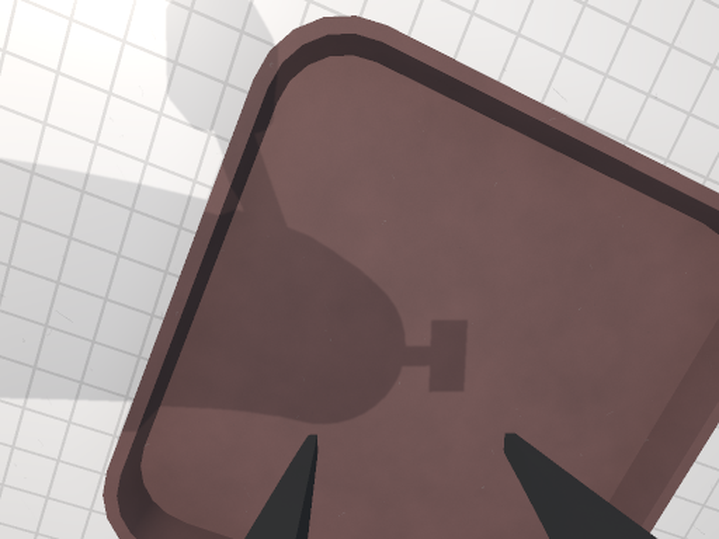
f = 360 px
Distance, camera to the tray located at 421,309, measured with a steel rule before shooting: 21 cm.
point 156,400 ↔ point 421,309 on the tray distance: 16 cm
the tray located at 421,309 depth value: 21 cm
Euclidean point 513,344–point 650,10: 20 cm
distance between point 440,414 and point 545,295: 10 cm
